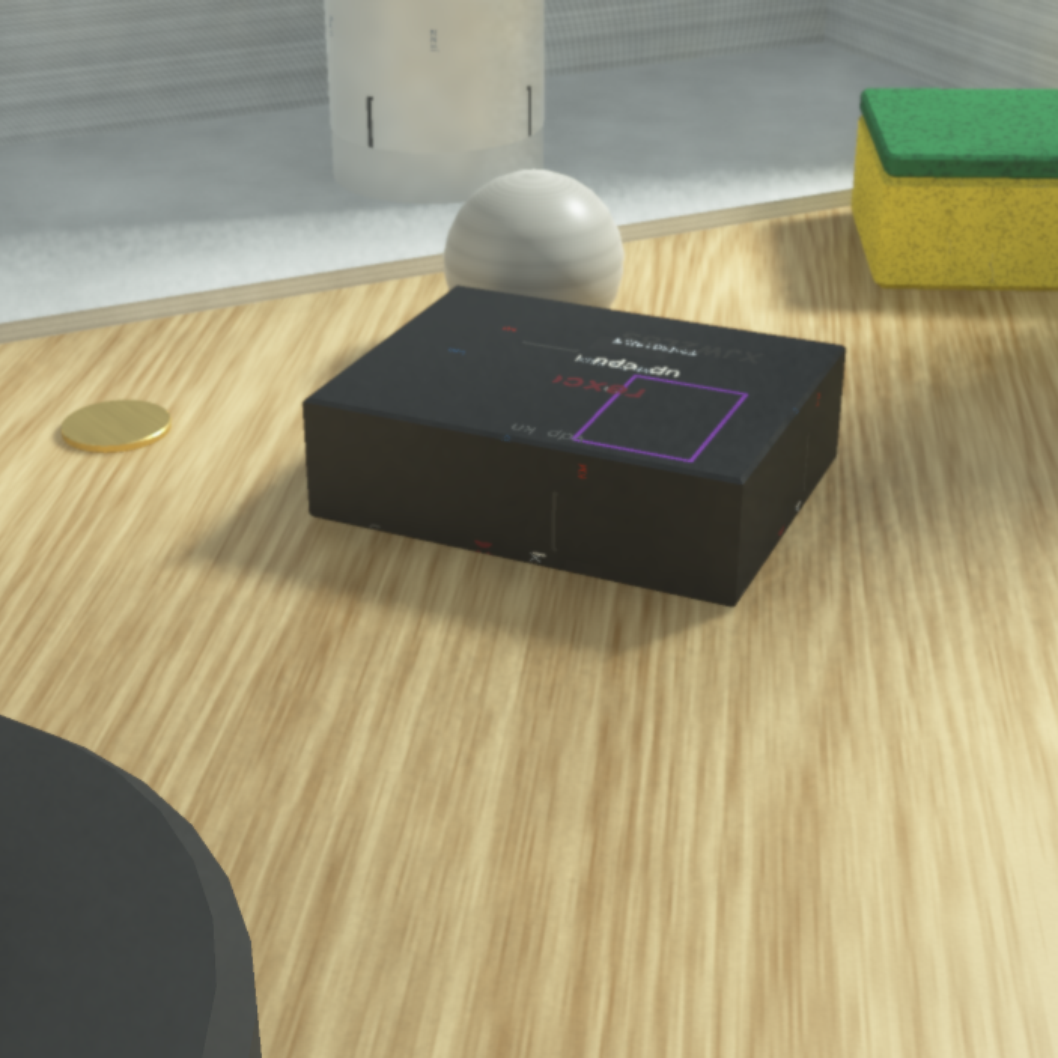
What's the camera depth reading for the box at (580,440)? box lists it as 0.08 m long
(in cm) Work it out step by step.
Actual size ≈ 8.0 cm (your figure)
Endpoints: (303, 401), (819, 480)
Size in the image = √((819 − 303)² + (480 − 401)²) = 522 px
Focal length ≈ 1830 px
Depth = focal length × actual size / size in the image = 1830 × 8.0 / 522 = 28.0 cm
